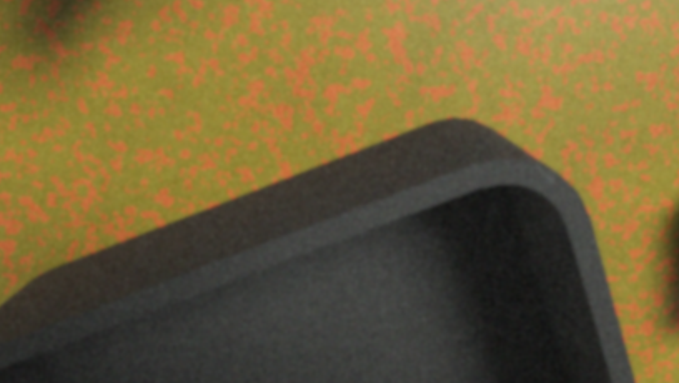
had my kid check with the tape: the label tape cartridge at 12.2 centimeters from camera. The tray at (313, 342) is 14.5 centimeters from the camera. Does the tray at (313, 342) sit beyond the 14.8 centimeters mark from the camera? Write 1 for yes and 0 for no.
0
